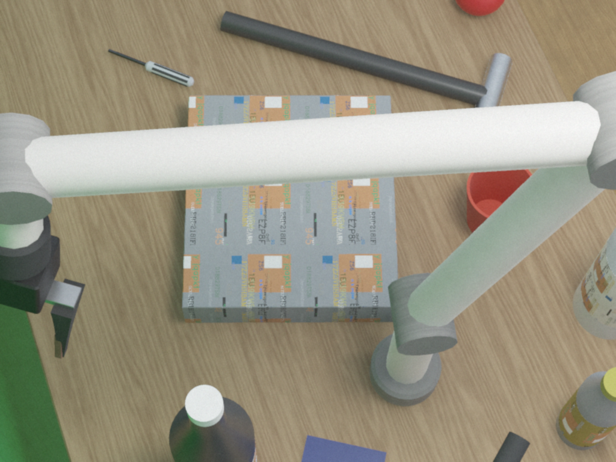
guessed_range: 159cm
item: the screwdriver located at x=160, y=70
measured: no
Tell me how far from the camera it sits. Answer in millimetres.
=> 1431
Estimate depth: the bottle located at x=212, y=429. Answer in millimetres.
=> 1004
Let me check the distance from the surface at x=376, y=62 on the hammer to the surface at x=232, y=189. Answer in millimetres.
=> 241
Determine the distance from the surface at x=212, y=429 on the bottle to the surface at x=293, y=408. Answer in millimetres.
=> 292
